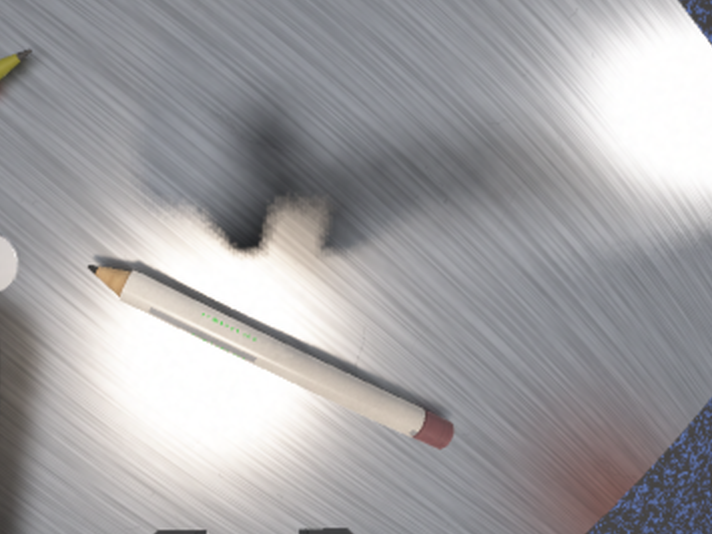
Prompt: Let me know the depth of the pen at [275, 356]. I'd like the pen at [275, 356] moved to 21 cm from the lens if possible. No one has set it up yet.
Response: about 17.8 cm

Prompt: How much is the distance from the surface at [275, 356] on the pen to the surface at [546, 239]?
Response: about 9.9 cm

